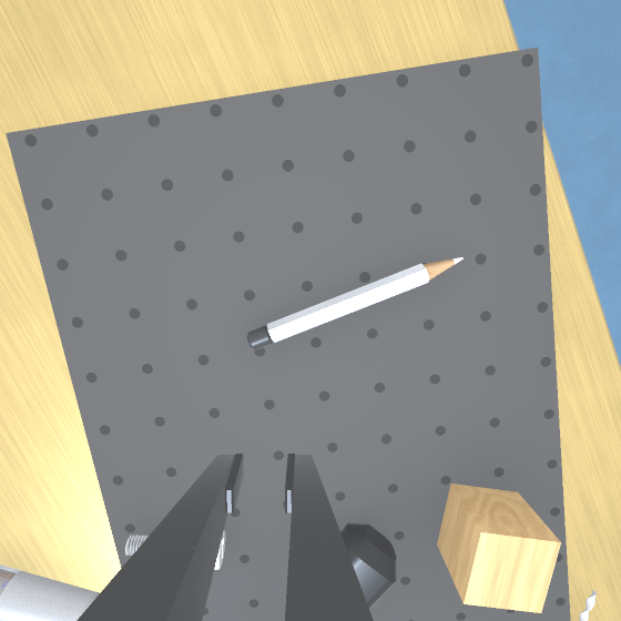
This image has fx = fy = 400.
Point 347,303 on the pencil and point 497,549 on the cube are 11 cm apart.
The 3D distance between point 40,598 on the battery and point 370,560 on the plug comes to 14 cm.
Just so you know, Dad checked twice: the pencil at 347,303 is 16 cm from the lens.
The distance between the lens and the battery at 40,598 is 17 cm.
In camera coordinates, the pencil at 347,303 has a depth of 16 cm.
